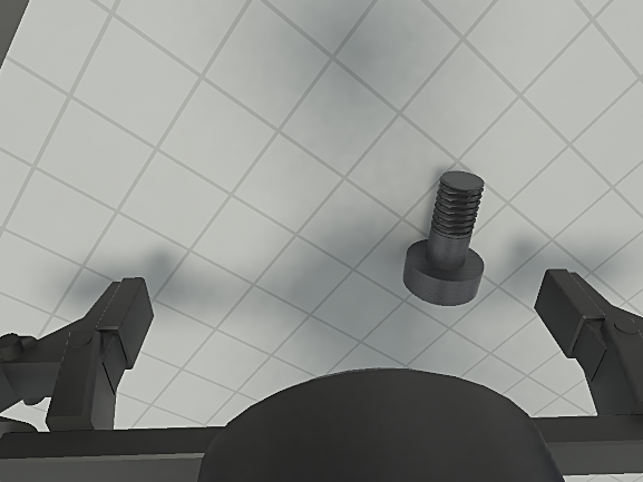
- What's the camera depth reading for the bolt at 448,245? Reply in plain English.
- Close to 128 mm.
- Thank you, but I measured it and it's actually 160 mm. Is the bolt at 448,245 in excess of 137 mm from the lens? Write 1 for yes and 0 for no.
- 1
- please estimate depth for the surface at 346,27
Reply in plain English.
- That's 139 mm.
